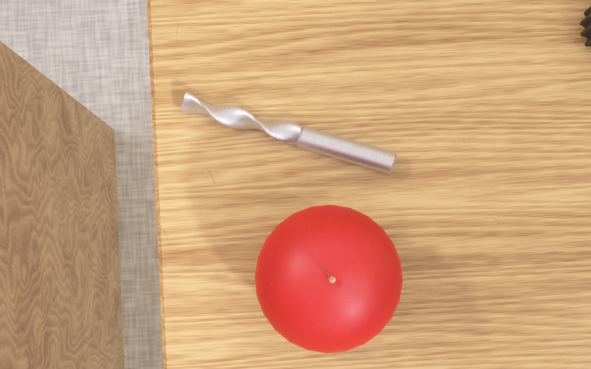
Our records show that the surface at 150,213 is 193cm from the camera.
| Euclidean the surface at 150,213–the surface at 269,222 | 133.1cm |
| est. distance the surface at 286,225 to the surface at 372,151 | 8.6cm |
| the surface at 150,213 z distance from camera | 193cm |
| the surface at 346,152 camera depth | 61.8cm |
